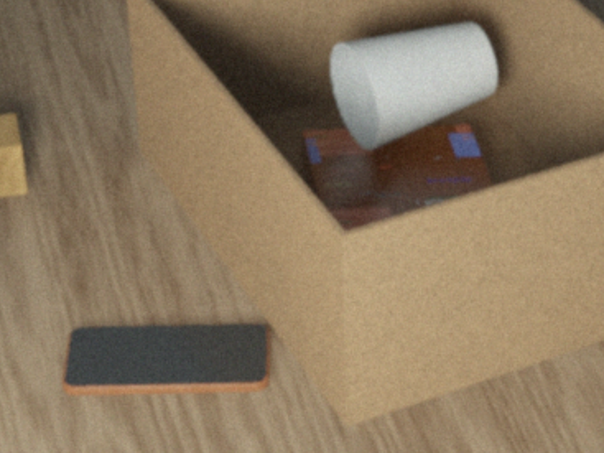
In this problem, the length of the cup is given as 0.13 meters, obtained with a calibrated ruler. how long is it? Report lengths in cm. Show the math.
True size = 13.0 cm, as given
So the length is 13.0 cm.
